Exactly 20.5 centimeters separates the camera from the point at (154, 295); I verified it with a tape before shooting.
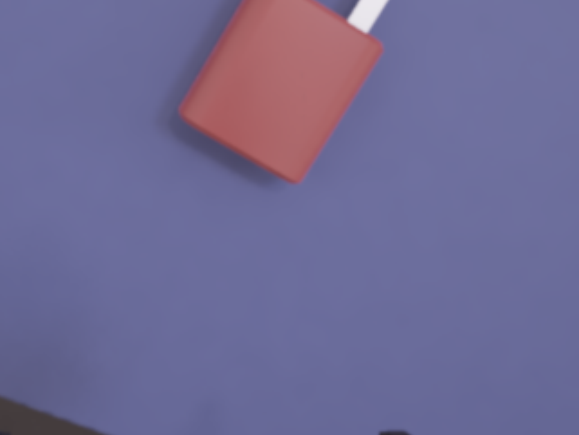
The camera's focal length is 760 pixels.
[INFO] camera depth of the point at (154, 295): 20.5 centimeters.
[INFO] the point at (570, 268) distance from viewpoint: 22.2 centimeters.
